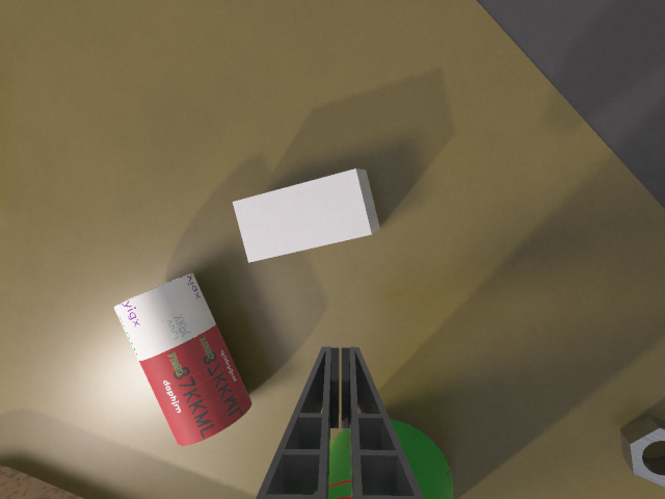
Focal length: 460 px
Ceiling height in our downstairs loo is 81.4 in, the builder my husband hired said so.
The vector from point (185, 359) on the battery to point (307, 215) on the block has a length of 2.8 in.
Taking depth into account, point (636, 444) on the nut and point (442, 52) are 6.1 in apart.
